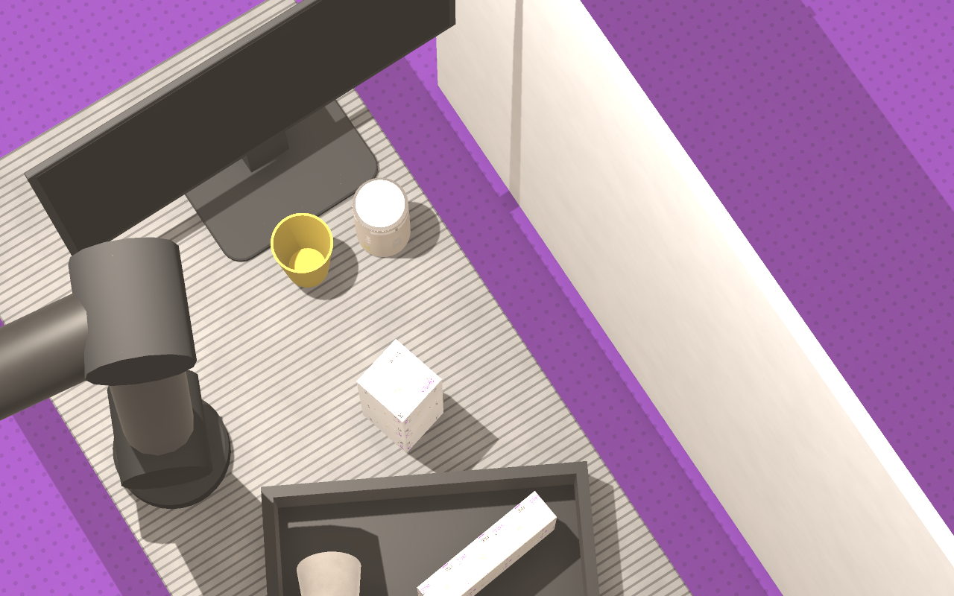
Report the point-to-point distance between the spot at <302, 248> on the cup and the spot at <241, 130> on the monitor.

0.22 m.

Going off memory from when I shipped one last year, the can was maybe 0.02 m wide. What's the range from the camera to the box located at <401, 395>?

2.78 m.

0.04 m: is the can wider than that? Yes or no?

Yes.

